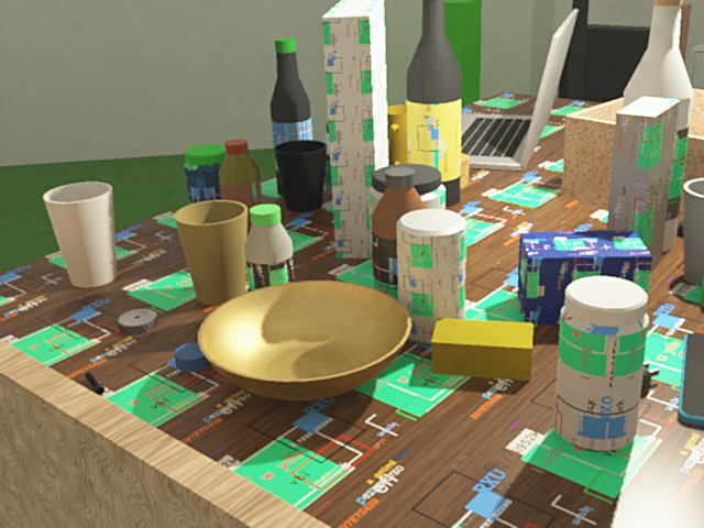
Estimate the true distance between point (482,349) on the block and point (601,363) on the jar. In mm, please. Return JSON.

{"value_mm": 148}

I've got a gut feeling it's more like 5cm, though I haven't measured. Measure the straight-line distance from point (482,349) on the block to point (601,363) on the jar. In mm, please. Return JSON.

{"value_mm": 148}

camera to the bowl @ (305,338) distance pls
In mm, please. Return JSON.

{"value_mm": 804}

